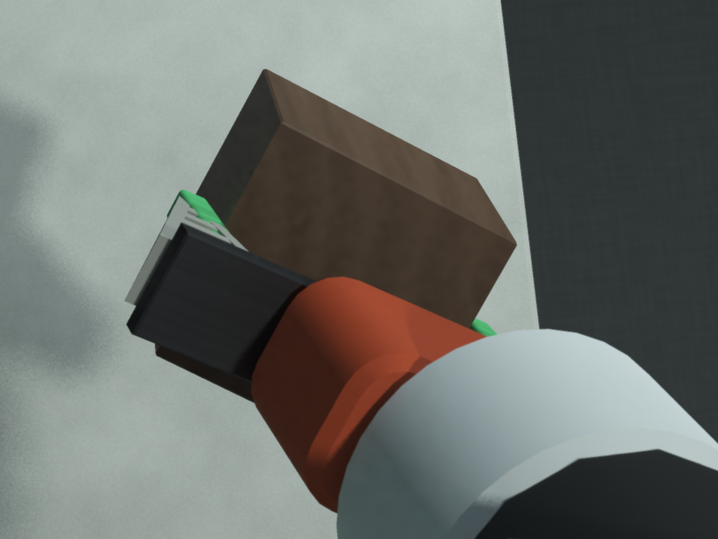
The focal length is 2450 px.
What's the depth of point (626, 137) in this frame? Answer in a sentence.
The depth of point (626, 137) is 166 centimeters.
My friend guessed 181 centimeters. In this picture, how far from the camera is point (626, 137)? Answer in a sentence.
Point (626, 137) is at a depth of 166 centimeters.
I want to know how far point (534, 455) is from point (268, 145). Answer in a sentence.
The vector from point (534, 455) to point (268, 145) has a length of 14 centimeters.
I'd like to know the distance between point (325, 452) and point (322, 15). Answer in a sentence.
Point (325, 452) and point (322, 15) are 45 centimeters apart.
